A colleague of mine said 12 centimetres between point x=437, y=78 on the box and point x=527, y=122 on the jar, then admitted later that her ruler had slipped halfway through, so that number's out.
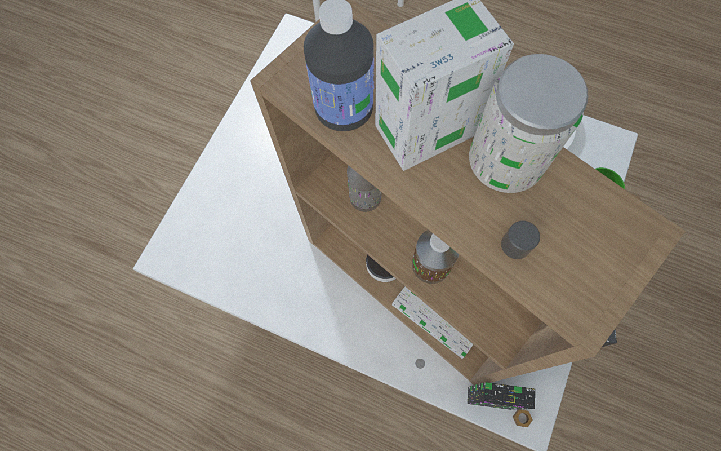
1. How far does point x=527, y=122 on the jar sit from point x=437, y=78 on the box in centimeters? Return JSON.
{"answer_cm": 8.6}
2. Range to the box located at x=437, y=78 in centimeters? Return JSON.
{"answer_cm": 43.6}
